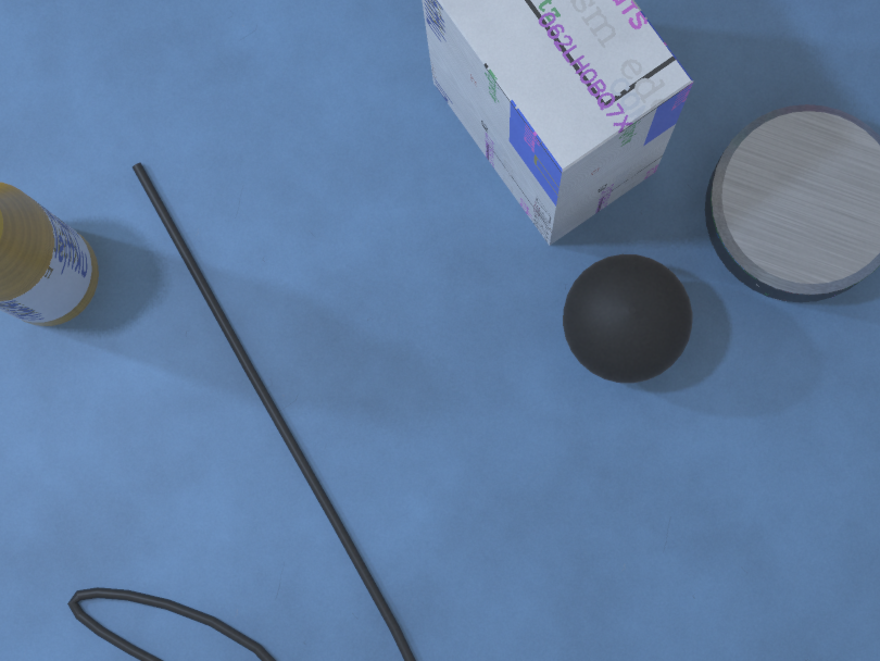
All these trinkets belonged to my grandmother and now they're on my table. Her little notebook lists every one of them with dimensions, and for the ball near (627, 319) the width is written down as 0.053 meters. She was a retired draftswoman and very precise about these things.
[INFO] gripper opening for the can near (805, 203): 0.084 meters
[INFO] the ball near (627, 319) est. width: 0.053 meters
